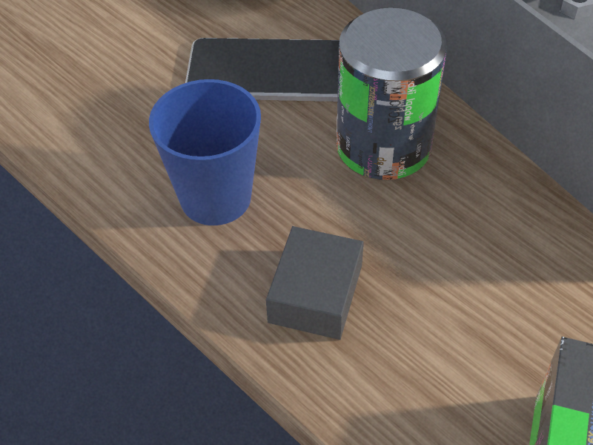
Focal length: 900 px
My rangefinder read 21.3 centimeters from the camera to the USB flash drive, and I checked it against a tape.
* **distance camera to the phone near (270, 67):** 74.8 centimeters
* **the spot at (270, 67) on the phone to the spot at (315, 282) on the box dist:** 23.6 centimeters
